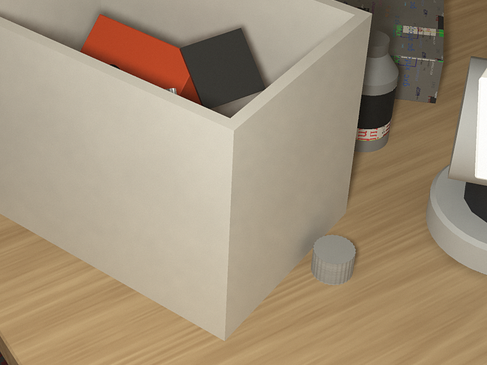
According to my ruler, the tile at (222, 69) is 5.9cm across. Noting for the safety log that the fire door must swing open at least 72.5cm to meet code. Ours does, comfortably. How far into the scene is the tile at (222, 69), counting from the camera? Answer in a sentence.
It's 91.3cm away.

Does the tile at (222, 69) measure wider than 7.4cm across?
No.

